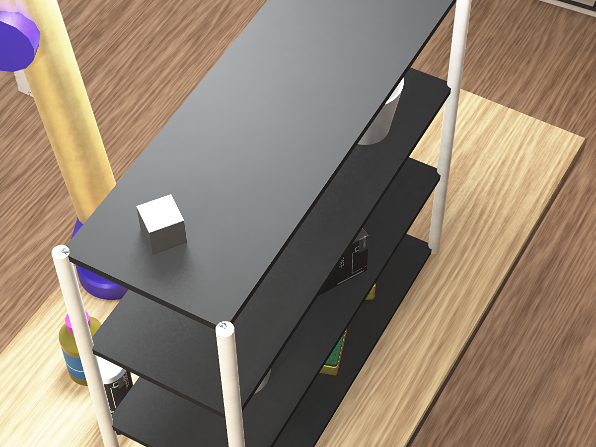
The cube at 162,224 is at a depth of 115.5 centimetres.
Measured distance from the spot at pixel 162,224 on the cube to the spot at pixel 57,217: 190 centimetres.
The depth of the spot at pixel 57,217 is 299.7 centimetres.
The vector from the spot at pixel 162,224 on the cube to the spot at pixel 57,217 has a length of 190 centimetres.
